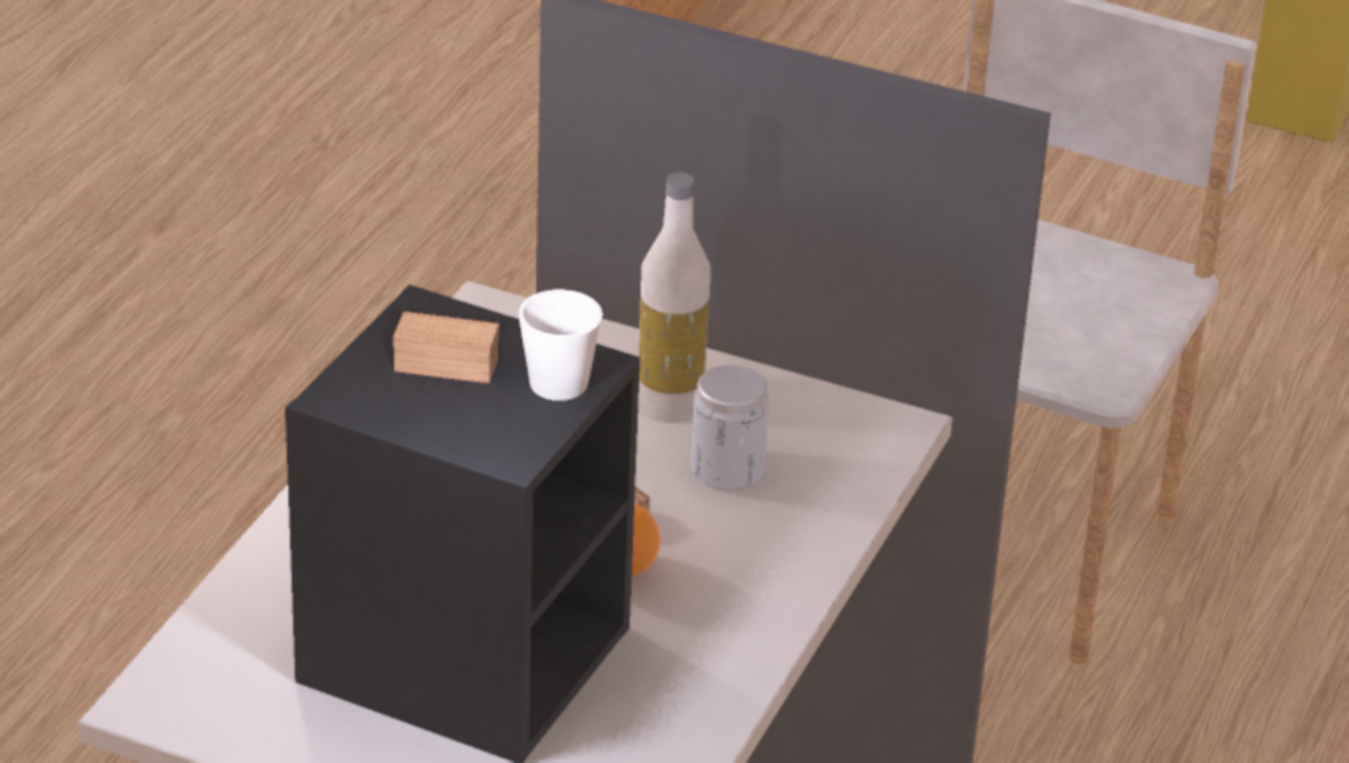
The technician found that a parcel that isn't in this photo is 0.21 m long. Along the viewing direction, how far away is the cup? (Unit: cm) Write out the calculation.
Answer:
True size ≈ 10.5 cm
Endpoints: (559, 291), (559, 399)
Size in pixels = 399 - 291 = 108 px
Focal length ≈ 3380 px
Distance = focal length × true size / size in pixels = 3380 × 10.5 / 108 = 328.6 cm
